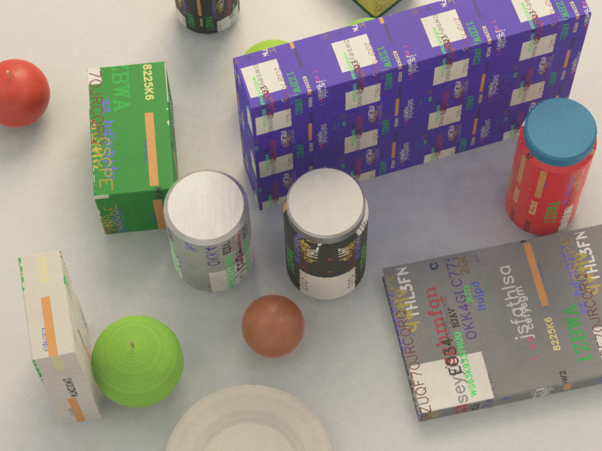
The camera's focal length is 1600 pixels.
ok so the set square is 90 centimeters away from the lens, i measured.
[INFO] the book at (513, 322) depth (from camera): 143 centimeters.
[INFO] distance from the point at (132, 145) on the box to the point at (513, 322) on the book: 38 centimeters.
